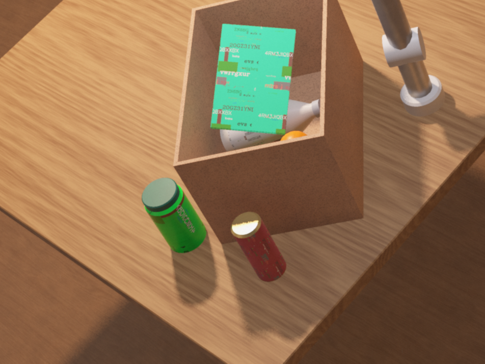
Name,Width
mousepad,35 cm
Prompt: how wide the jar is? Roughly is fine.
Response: About 7 cm

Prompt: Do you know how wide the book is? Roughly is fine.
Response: About 13 cm

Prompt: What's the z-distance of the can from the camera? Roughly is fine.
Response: About 218 cm

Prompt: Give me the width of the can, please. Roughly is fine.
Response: About 5 cm

